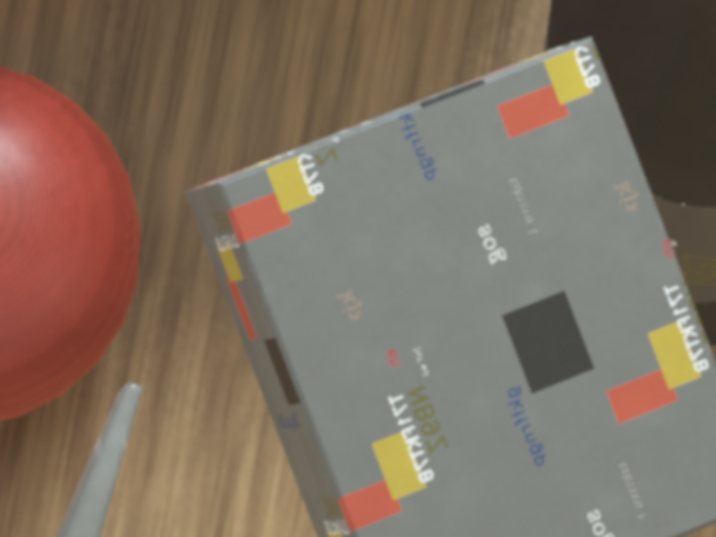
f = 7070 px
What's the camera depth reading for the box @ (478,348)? ~115.5cm
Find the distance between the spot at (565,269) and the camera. ~115.9cm
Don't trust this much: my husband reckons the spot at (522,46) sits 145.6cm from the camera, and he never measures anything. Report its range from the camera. ~139.4cm
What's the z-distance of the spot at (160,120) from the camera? ~139cm
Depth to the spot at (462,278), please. ~115.5cm
